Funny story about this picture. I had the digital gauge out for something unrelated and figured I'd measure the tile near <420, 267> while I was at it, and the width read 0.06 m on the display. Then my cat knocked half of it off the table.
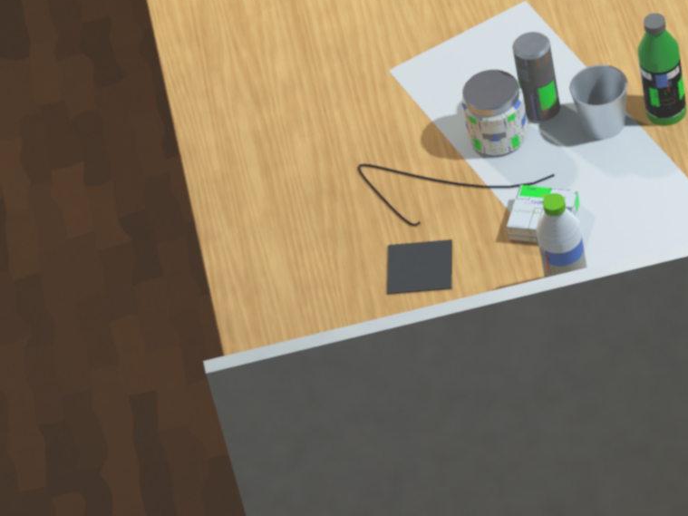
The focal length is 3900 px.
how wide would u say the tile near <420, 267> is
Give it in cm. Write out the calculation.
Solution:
Physical span: about 6.0 cm (given)
Answer: 6.0 cm
